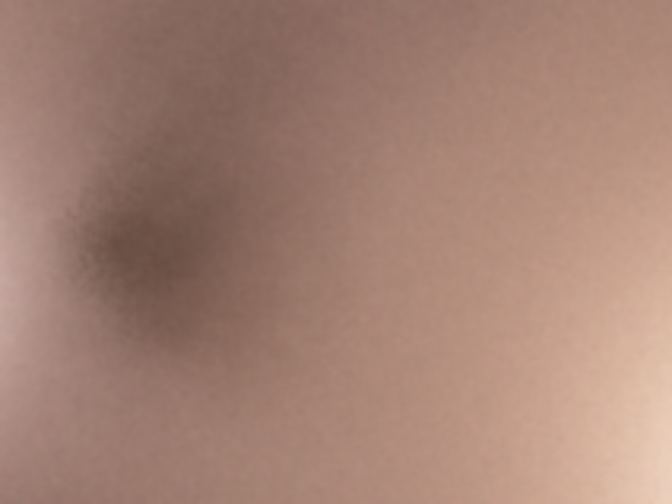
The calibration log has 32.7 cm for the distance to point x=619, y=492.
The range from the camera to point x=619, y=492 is 32.7 cm.
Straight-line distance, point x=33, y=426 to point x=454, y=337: 10.2 cm.
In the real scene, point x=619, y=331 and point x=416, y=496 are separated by 6.2 cm, point to point.
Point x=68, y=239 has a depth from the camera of 29.8 cm.
